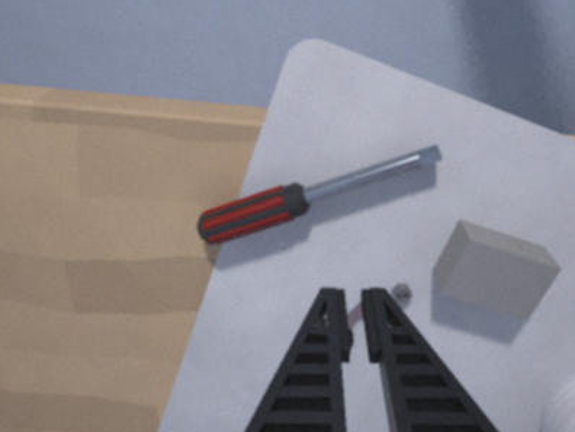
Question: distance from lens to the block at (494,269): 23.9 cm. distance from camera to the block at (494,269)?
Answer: 23.9 cm

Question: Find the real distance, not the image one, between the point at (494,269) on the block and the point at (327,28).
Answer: 93.2 cm

